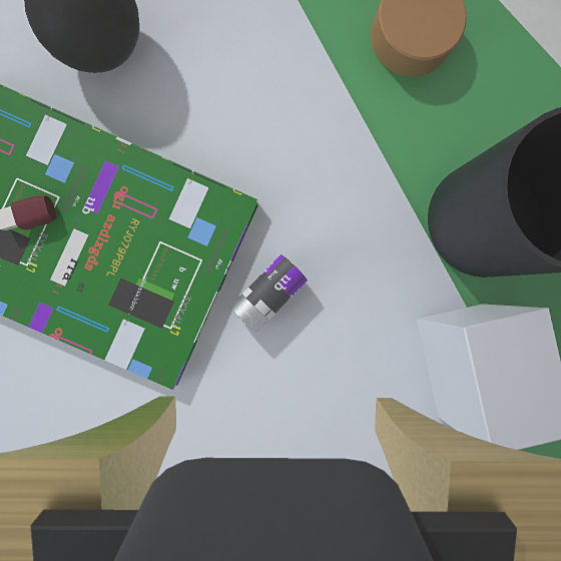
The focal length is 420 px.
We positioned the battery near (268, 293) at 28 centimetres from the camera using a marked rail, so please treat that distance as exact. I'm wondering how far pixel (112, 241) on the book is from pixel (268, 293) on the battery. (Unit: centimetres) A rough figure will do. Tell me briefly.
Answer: Straight line: 11 centimetres.
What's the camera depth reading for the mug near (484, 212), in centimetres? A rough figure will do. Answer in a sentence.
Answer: The camera is 23 centimetres from the mug near (484, 212).
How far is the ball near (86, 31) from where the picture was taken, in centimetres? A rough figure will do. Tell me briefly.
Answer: 25 centimetres from the camera.
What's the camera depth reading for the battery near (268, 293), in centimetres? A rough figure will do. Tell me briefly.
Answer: 28 centimetres.
